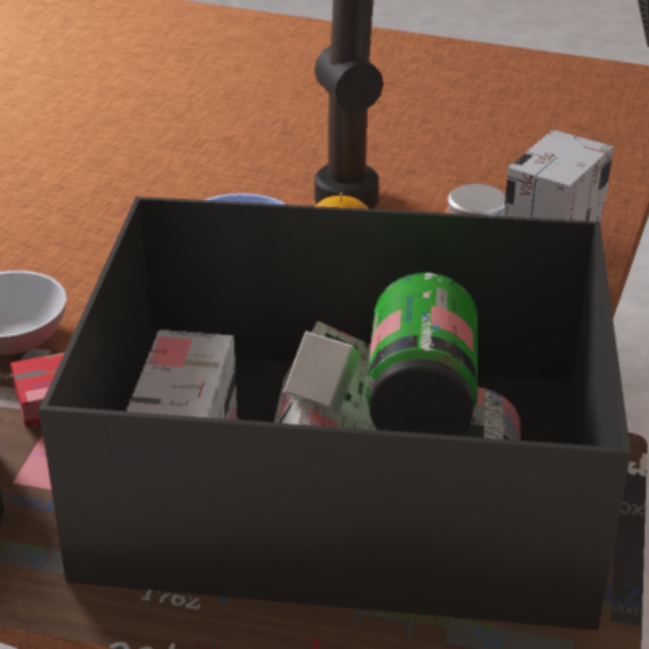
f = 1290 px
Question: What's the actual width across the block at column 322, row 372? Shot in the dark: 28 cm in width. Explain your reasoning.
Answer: Depth ≈ 101.1 cm
Endpoints: (295, 362), (348, 381)
Size in pixels = √((348 - 295)² + (381 - 362)²) = 56 px
True size = depth × size in pixels / focal length = 101.1 × 56 / 1290 = 4.4 cm
